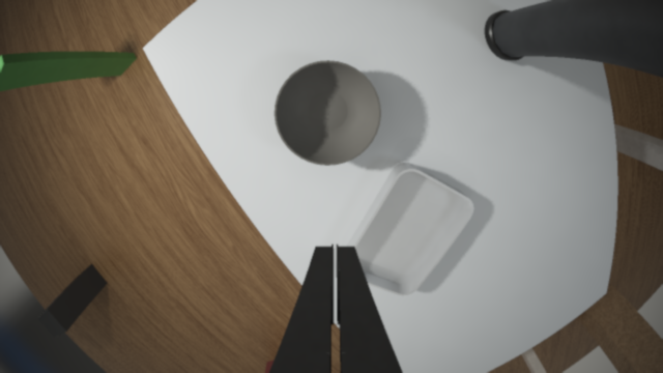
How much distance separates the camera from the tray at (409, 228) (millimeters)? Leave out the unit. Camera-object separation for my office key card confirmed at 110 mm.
501
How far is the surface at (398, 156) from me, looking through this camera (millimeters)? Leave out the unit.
456
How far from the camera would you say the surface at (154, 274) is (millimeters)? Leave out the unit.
1730
